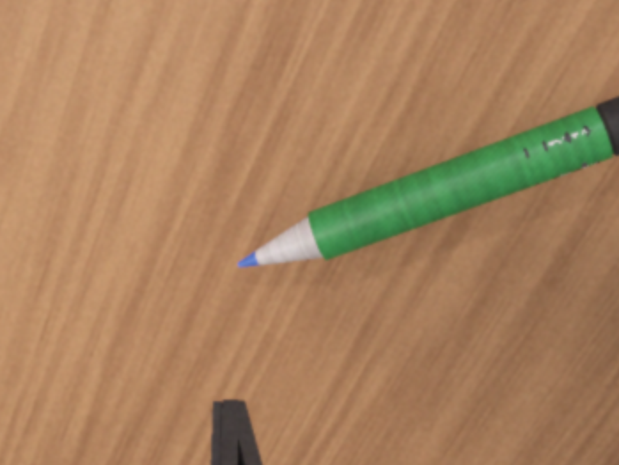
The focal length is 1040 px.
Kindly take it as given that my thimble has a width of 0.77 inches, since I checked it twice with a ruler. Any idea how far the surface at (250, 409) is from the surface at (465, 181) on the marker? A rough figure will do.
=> 3 inches
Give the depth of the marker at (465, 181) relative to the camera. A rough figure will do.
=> 9 inches
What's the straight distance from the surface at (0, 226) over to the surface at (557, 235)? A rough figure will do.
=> 5 inches
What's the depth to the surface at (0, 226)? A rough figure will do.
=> 9 inches
